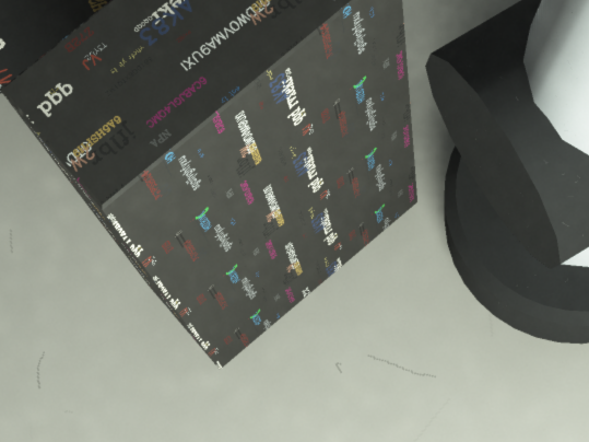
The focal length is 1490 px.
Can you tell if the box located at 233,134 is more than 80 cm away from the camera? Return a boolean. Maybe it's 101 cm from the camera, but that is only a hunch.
False
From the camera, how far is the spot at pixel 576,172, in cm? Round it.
39
